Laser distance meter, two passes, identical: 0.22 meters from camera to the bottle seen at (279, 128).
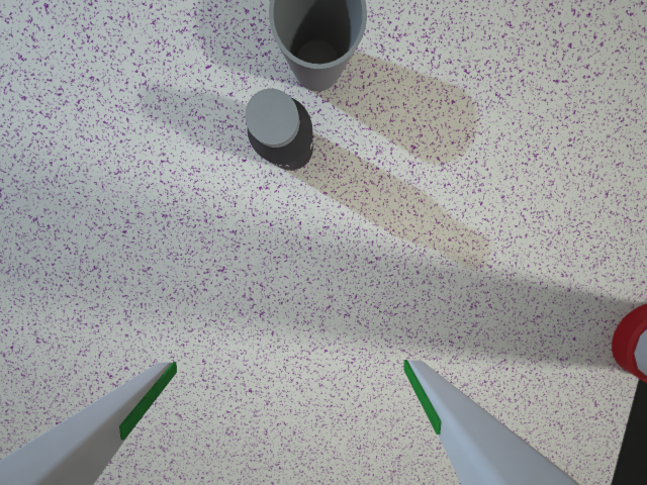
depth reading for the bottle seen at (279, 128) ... 0.22 meters.
